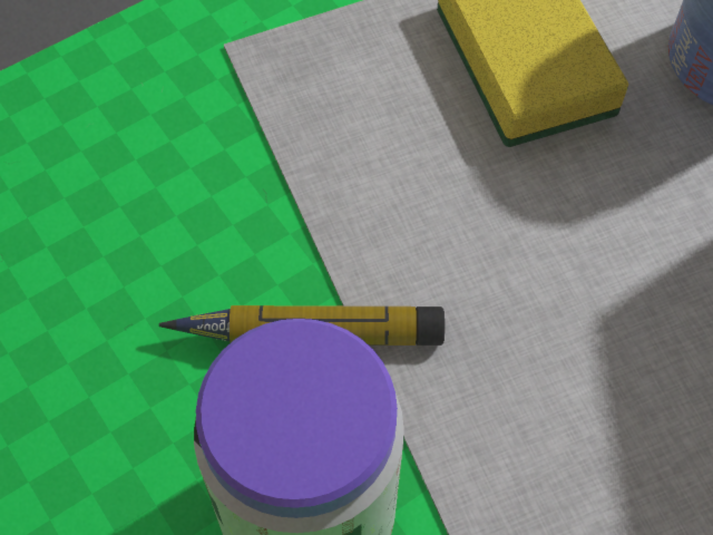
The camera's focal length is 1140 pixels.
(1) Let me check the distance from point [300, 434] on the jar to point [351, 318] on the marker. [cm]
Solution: 12.9
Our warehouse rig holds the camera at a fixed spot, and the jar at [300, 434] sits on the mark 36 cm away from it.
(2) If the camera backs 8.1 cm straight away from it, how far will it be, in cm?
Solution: 44.1
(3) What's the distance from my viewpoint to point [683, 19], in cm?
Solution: 54.3
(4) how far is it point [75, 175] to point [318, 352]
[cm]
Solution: 22
